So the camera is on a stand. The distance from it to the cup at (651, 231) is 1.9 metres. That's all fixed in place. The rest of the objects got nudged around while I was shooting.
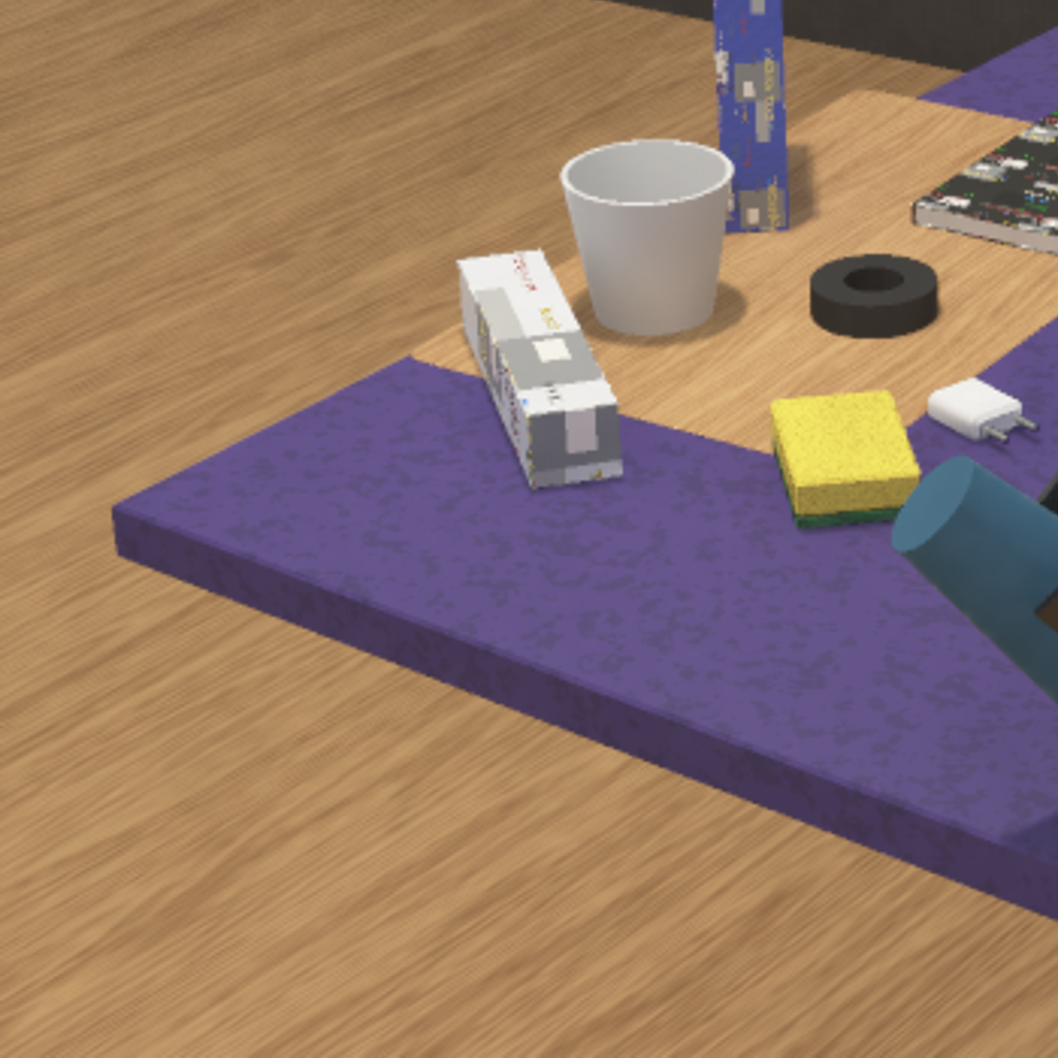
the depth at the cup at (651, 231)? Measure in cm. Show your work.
Depth ~ 190.0 cm (from the question)
So the depth is 190.0 cm.
